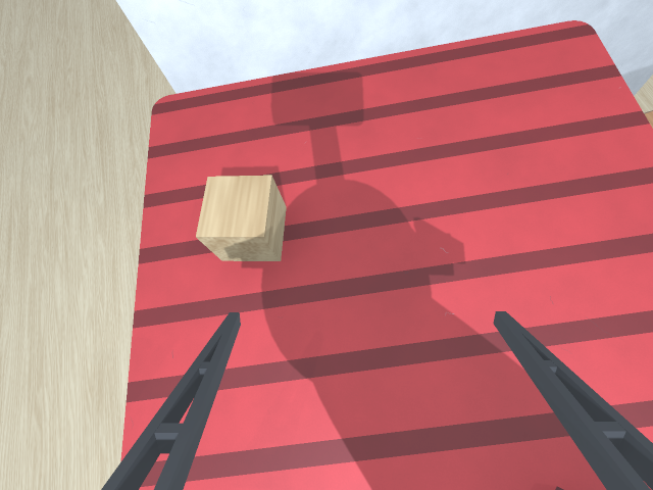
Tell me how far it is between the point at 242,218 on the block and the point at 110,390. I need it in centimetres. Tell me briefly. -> About 124.2 cm apart.
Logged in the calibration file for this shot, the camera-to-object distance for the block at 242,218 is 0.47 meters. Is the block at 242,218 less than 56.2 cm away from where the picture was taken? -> Yes.
